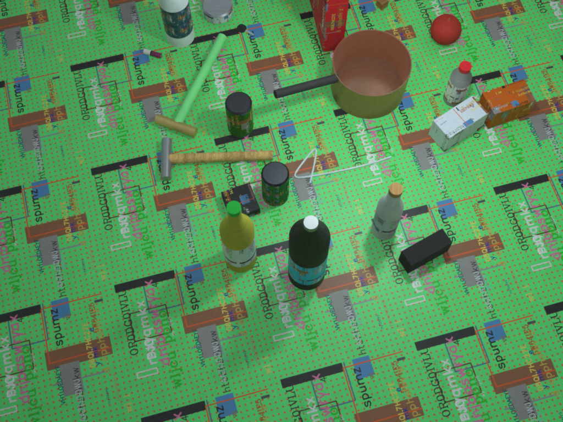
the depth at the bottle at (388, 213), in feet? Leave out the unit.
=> 6
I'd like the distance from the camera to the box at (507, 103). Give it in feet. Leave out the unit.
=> 6
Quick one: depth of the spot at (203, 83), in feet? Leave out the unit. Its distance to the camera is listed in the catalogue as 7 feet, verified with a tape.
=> 7
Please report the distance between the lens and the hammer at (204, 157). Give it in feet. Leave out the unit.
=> 7
